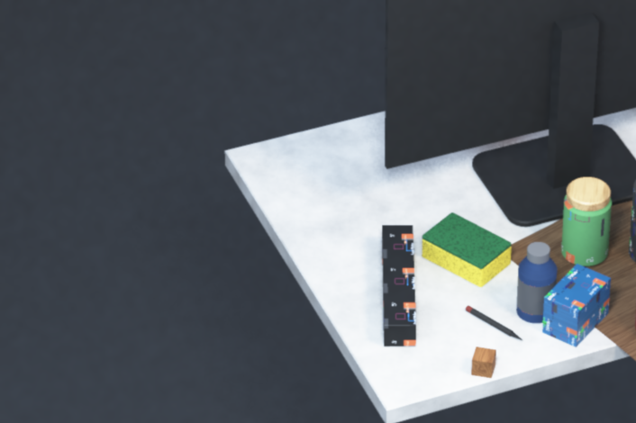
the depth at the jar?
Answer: 4.2 m
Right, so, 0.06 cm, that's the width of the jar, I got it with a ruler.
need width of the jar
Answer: 0.06 cm can't be right. It looks like about 0.06 m.
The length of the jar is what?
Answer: 0.12 m
